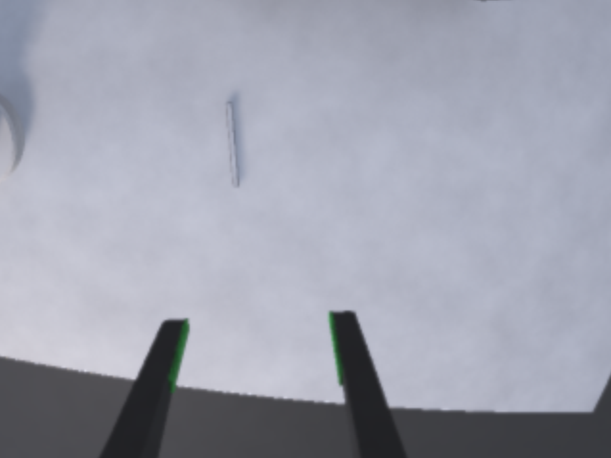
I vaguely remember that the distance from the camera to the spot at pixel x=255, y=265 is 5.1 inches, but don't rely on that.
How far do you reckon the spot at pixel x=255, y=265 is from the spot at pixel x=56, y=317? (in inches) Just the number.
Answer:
8.1
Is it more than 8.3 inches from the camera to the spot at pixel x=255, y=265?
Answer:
Yes.
